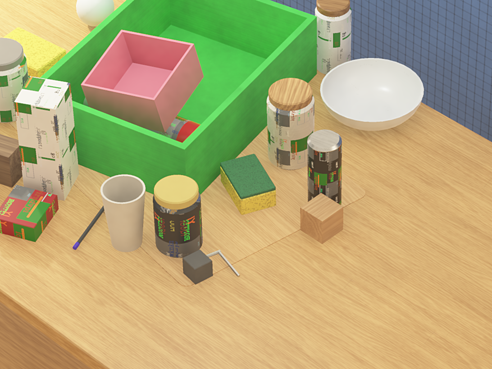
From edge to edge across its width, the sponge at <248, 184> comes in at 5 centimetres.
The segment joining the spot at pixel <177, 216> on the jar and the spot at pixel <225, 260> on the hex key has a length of 8 centimetres.
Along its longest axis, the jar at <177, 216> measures 9 centimetres.
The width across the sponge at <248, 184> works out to 5 centimetres.
